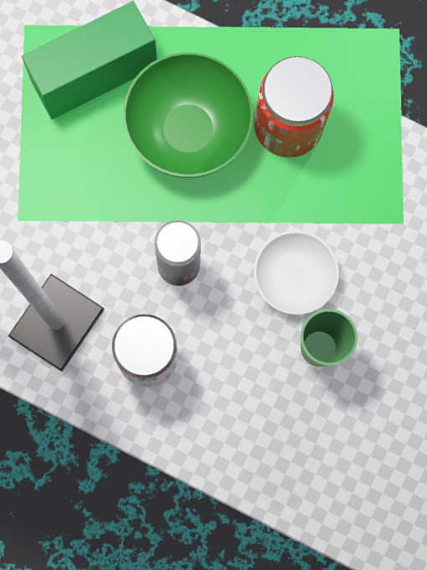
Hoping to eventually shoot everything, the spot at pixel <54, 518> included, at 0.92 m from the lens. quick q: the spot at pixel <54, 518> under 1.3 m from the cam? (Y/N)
N

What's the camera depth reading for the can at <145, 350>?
about 1.28 m

